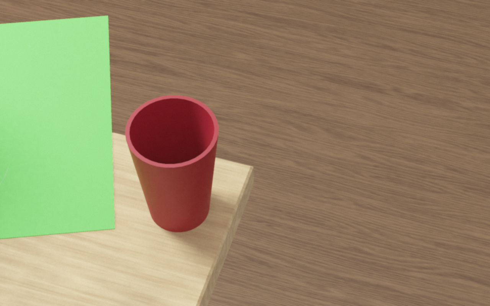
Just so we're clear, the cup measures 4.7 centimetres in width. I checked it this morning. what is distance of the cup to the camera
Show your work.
Physical span ≈ 4.7 cm (as stated)
Opposite edges: (138, 175), (216, 150)
Span in pixels = √((216 - 138)² + (175 - 150)²) = 82 px
Focal length ≈ 1120 px
Depth = focal length · physical span / span in pixels = 1120 · 4.7 / 82 = 64.2 cm
